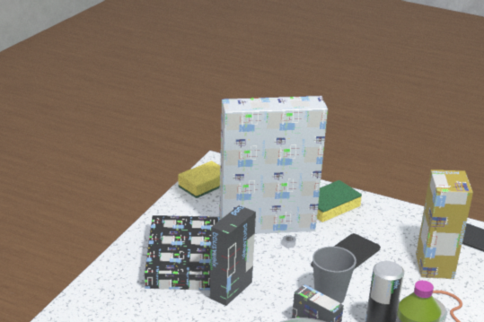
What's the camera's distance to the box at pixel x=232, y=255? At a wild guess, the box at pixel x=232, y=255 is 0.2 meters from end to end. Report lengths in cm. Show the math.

Real size ≈ 17.6 cm
Opposite edges: (229, 302), (234, 209)
Apparent size = sqrt((234 - 229)^2 + (302 - 209)^2) = 93 px
Focal length ≈ 880 px
Distance from the camera = focal length * real size / apparent size = 880 * 17.6 / 93 = 166.5 cm
